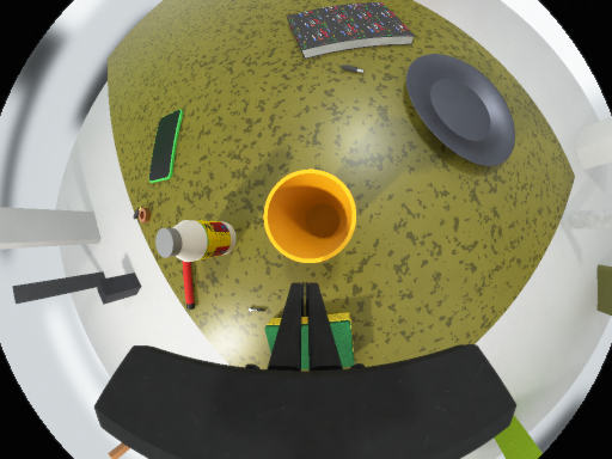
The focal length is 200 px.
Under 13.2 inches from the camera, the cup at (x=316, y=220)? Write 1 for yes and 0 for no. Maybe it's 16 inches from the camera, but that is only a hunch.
1
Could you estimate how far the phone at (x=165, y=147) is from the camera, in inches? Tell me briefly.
11.7 inches.
